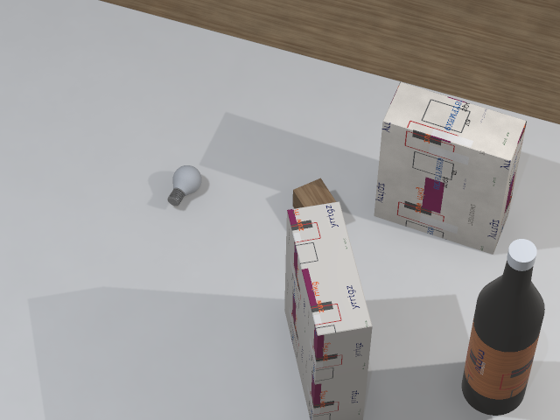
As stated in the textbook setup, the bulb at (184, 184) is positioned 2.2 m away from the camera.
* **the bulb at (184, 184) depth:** 2.2 m
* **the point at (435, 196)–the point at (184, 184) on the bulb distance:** 0.3 m
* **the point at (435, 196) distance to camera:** 2.1 m
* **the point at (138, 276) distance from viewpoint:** 2.2 m
